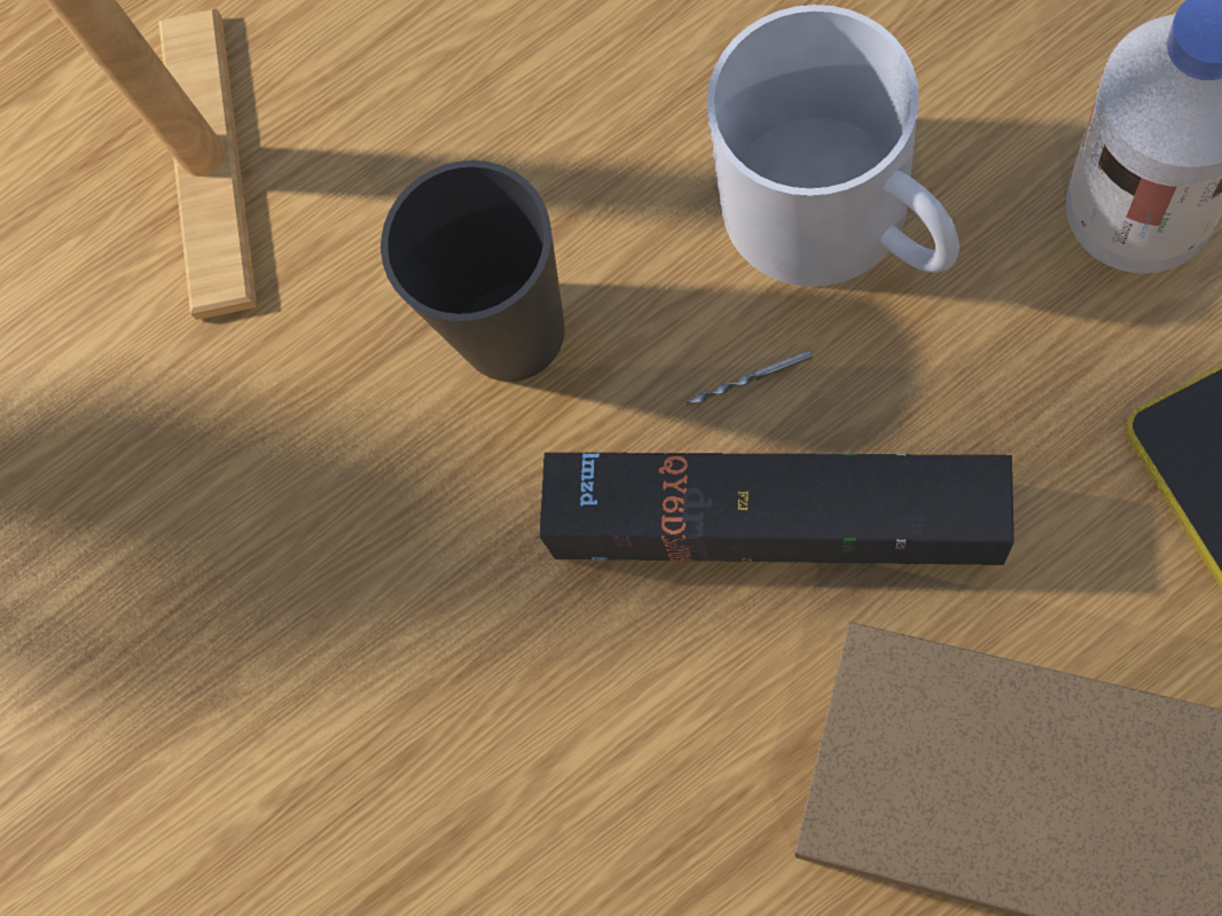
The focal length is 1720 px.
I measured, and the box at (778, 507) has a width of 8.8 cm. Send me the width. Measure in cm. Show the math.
Physical size = 8.8 cm, as given
So the width is 8.8 cm.
